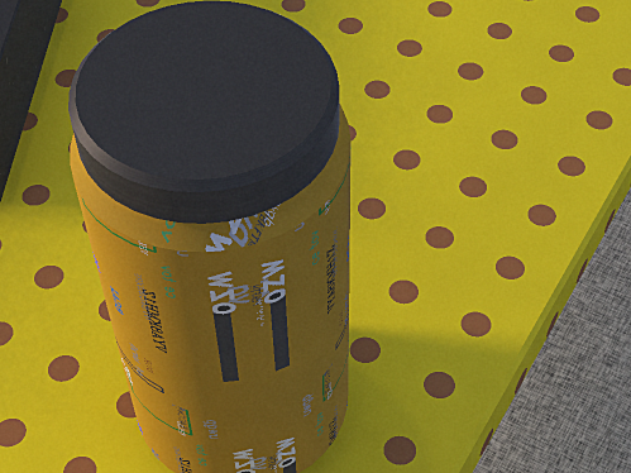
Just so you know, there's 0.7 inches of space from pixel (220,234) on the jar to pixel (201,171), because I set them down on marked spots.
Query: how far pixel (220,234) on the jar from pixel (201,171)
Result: 0.7 inches
